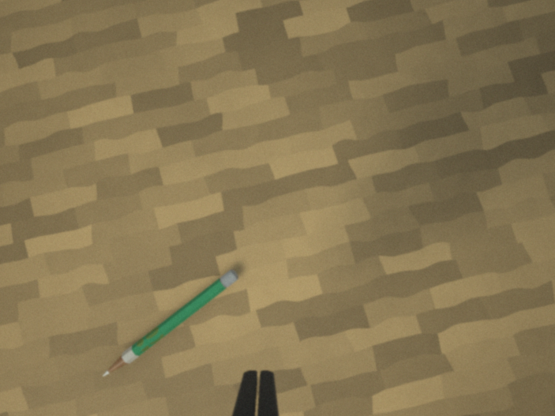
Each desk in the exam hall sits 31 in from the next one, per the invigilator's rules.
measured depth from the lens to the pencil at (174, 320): 7.7 in
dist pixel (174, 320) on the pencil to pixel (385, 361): 4.7 in
